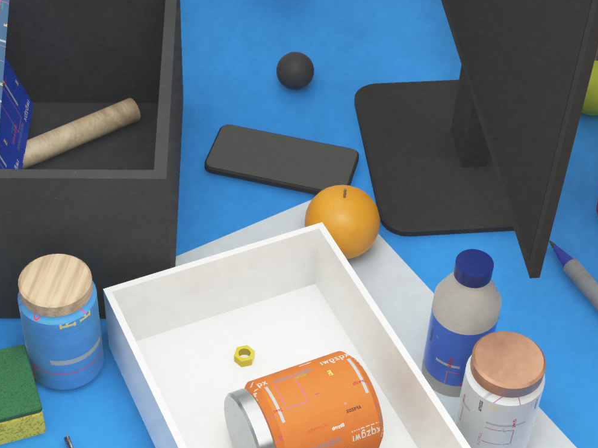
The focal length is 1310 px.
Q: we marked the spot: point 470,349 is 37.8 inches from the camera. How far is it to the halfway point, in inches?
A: 18.9
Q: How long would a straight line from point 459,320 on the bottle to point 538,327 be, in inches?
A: 5.6
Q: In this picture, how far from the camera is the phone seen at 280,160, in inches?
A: 46.1
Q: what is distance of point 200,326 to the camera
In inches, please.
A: 40.8
